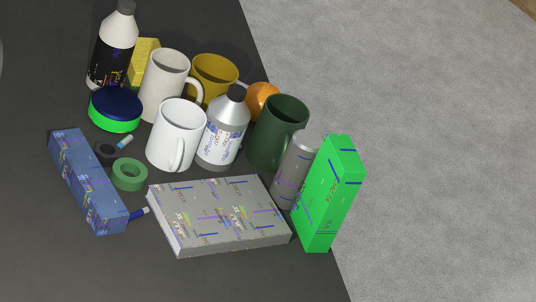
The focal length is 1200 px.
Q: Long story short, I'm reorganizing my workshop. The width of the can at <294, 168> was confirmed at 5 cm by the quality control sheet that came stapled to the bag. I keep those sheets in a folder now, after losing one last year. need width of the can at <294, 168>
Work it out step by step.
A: Real size ≈ 5.0 cm, as given
No estimate is needed, so the answer is 5.0 cm.
